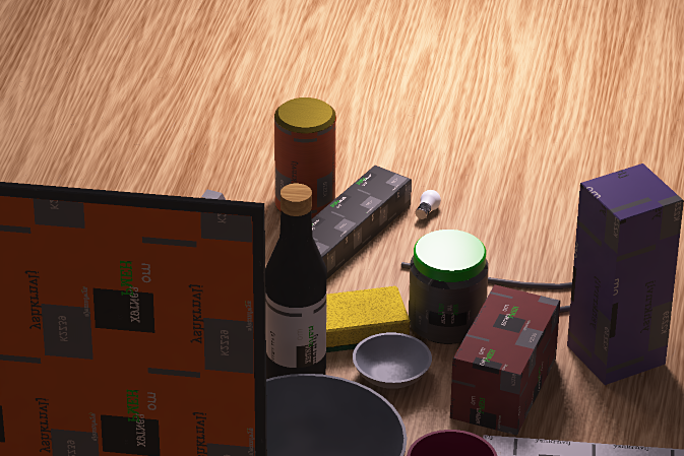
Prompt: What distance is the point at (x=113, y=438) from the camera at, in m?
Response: 2.25

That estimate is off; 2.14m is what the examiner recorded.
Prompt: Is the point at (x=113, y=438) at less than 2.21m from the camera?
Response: yes

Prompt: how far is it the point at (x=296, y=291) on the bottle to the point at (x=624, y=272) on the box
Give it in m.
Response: 0.3

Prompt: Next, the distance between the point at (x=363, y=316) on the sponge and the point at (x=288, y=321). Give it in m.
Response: 0.13

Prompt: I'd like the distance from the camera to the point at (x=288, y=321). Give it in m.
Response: 2.4

